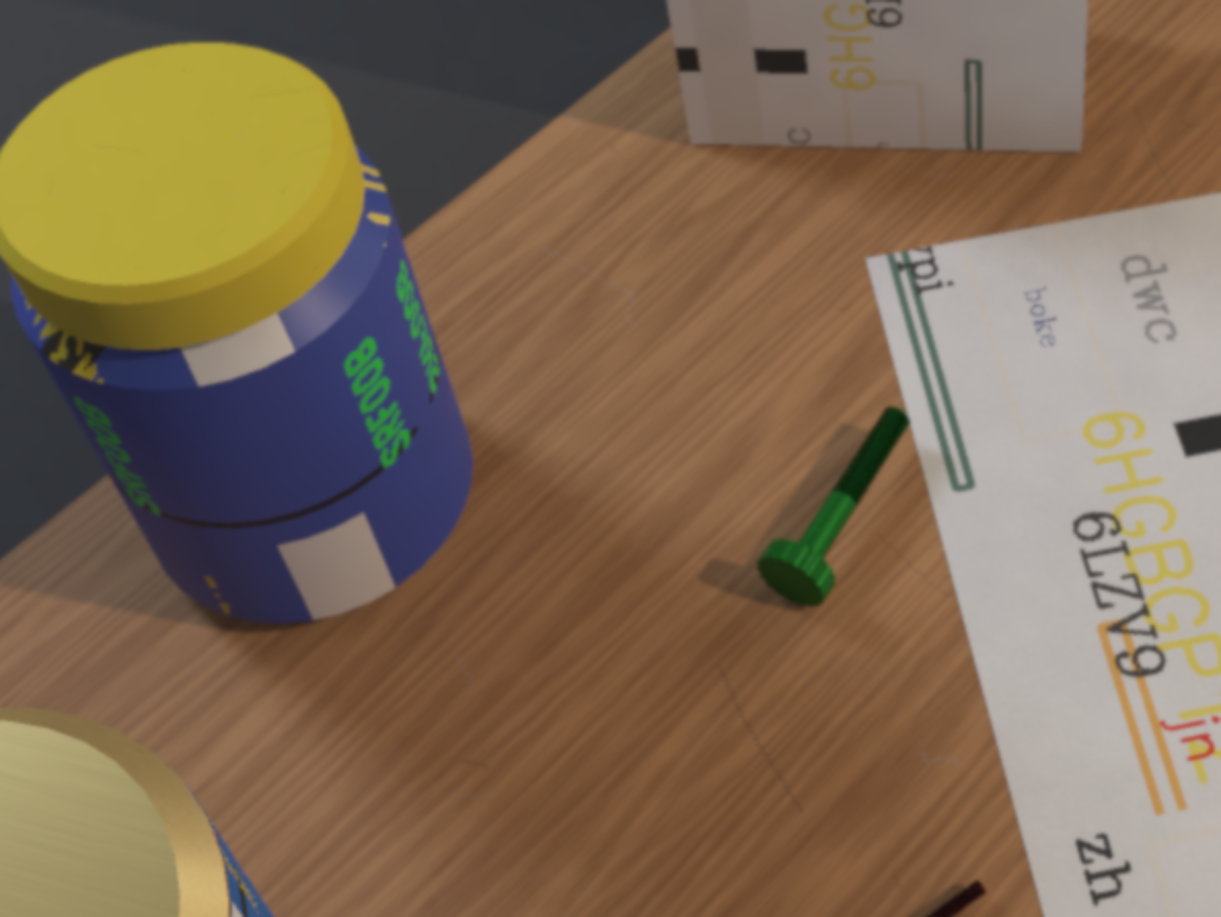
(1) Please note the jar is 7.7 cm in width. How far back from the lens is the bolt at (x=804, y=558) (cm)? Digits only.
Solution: 48.7
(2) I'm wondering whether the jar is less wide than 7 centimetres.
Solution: No
